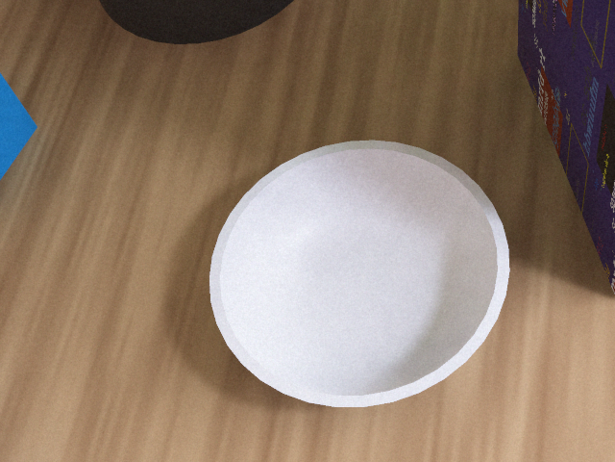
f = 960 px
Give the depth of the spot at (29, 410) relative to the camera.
~27.4 centimetres
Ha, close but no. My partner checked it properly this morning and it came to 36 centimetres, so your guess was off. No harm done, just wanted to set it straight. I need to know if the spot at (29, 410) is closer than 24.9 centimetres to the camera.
no
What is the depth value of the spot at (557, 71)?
~34.2 centimetres
